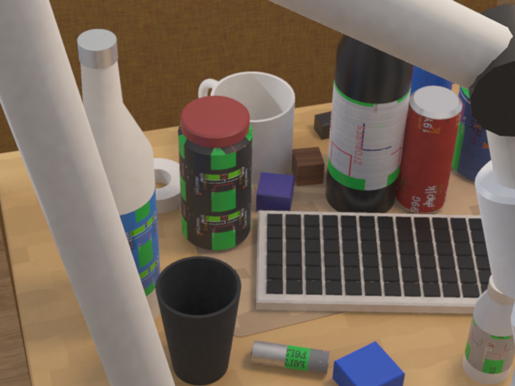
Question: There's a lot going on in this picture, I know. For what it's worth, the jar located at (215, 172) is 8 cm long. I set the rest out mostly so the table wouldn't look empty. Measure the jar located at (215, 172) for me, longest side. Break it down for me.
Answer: True span ≈ 8.0 cm (as stated)
So the length is 8.0 cm.
